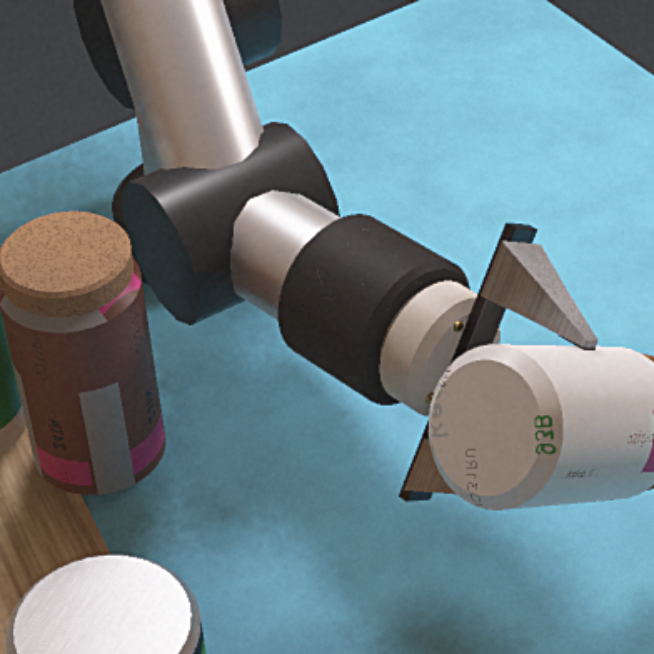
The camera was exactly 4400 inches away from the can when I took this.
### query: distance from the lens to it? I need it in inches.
About 32.8 inches, going by the photo. Is 4400 inches a typo?

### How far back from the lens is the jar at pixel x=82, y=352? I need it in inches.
Approx. 34.5 inches.

